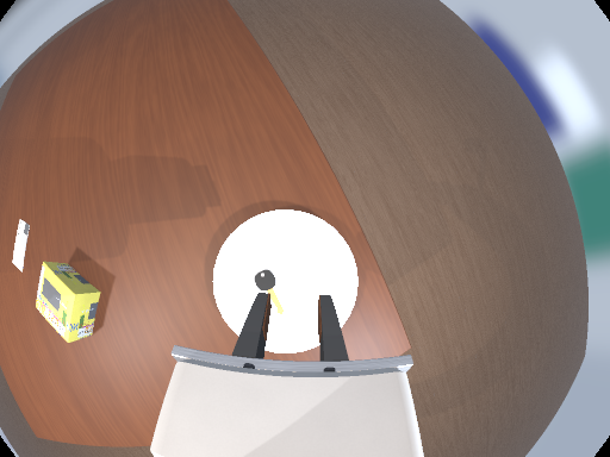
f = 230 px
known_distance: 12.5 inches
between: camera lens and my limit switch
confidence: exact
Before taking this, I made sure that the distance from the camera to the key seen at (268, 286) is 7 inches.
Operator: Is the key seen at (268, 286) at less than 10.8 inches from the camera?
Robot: yes
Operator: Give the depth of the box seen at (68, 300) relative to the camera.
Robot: 4.5 inches
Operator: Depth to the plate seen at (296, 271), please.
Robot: 7.3 inches
